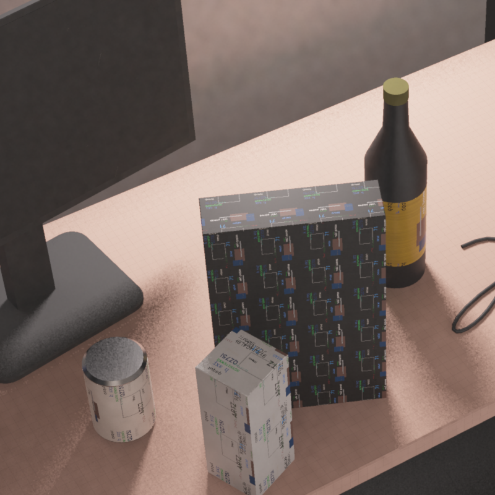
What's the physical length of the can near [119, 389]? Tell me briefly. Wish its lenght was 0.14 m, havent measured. Approximately 0.13 m.
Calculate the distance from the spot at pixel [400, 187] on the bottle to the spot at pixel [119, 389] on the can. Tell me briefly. Somewhere around 0.41 m.
